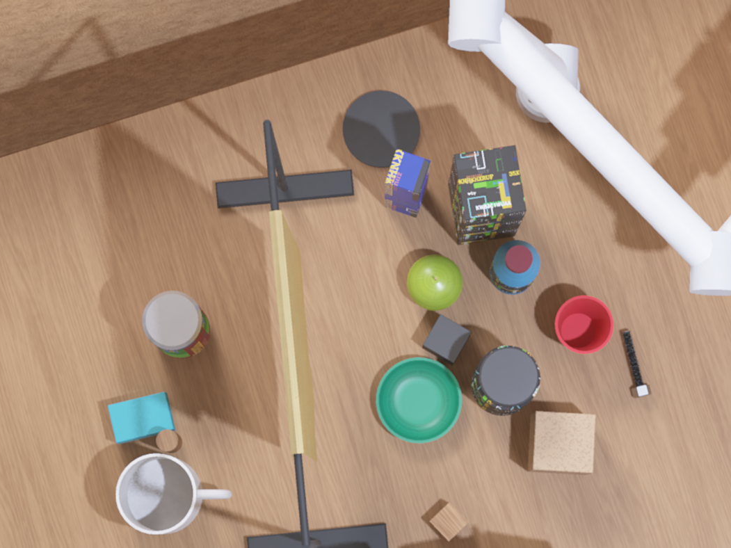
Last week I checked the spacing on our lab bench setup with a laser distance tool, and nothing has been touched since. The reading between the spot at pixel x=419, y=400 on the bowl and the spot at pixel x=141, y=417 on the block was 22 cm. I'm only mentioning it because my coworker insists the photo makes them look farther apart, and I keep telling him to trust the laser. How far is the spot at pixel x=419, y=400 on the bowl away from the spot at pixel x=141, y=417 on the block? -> I get 22 cm.
